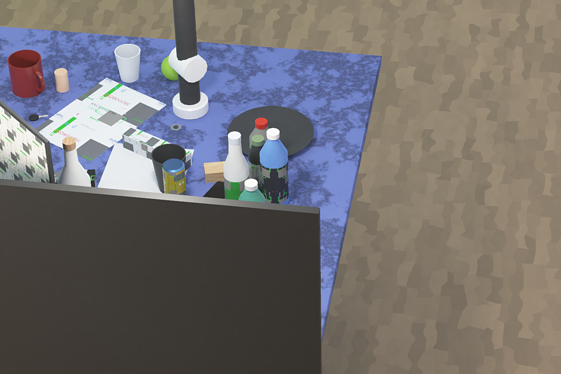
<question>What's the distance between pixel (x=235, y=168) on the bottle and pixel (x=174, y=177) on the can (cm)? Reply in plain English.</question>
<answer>Straight-line distance, pixel (x=235, y=168) on the bottle to pixel (x=174, y=177) on the can: 15 cm.</answer>
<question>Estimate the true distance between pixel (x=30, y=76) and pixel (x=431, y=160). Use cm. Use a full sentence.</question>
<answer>The distance from pixel (x=30, y=76) to pixel (x=431, y=160) is 149 cm.</answer>
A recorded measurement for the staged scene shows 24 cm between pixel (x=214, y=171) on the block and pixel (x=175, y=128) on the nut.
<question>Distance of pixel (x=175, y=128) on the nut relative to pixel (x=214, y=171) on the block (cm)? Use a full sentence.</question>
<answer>Measured in 3D, the distance from pixel (x=214, y=171) on the block to pixel (x=175, y=128) on the nut is 24 cm.</answer>
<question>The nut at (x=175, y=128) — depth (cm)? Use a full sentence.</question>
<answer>The camera sees the nut at (x=175, y=128) at a depth of 440 cm.</answer>
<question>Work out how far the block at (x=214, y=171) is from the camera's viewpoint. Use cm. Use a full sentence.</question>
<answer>The depth of the block at (x=214, y=171) is 422 cm.</answer>
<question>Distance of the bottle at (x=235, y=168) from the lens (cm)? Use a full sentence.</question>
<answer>The z-distance from the camera to the bottle at (x=235, y=168) is 403 cm.</answer>
